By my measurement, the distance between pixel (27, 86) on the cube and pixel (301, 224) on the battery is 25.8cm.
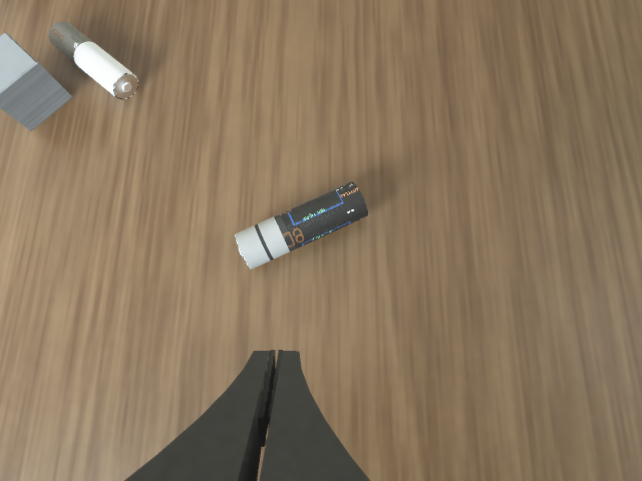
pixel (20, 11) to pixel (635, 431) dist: 63.3cm
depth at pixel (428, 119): 36cm
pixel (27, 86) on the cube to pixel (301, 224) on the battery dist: 25.8cm
